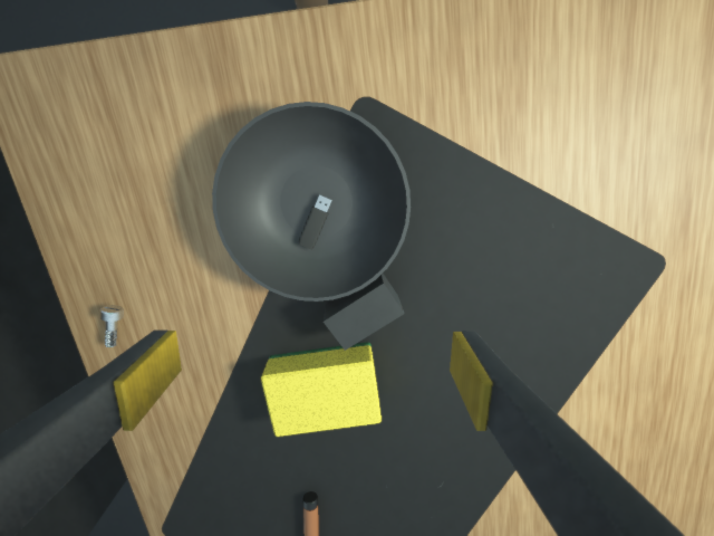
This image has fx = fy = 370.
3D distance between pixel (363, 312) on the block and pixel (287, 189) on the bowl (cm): 12.8
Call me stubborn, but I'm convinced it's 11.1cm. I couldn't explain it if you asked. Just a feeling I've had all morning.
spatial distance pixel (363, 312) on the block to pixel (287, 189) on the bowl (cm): 12.8
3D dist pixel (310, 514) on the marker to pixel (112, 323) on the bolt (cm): 29.5
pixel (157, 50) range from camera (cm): 30.3
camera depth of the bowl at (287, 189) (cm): 33.2
